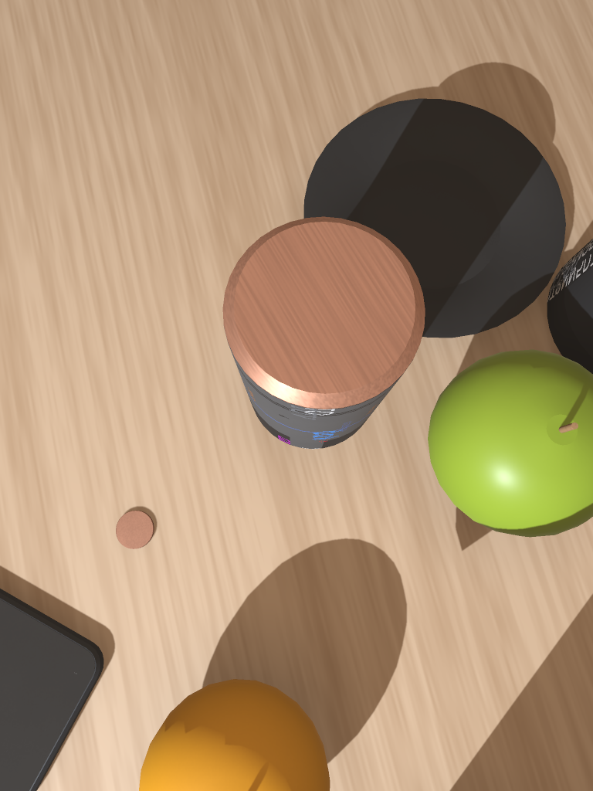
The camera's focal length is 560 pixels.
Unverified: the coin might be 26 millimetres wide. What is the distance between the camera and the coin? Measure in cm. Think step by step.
True span ≈ 1.9 cm
Edge pixels: (116, 529), (154, 529)
Span in pixels = 154 - 116 = 38 px
Distance = focal length · true span / span in pixels = 560 · 1.9 / 38 = 28.0 cm
